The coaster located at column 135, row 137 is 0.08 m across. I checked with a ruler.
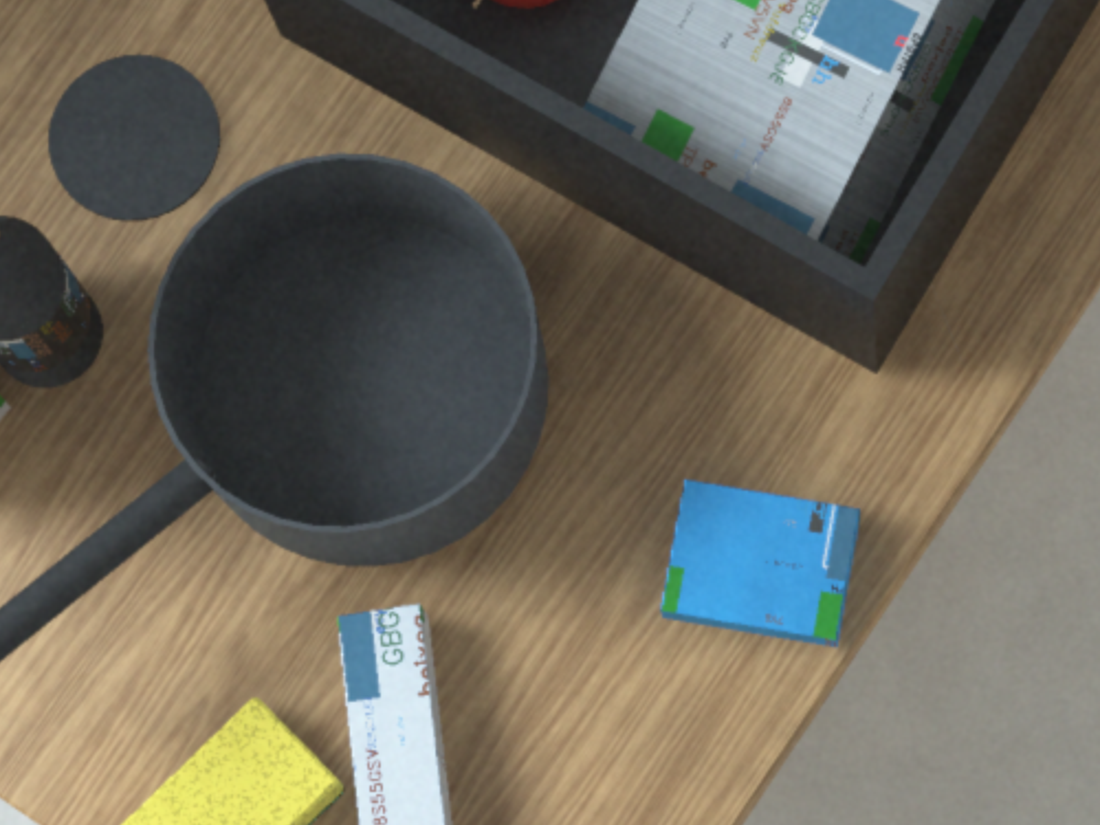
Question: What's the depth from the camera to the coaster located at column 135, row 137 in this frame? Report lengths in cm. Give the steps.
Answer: Real size: about 8.0 cm (as stated)
Edges: (49, 138), (218, 138)
Apparent size = 218 - 49 = 169 px
Focal length: about 4540 px
Depth = focal length * real size / apparent size = 4540 * 8.0 / 169 = 214.9 cm
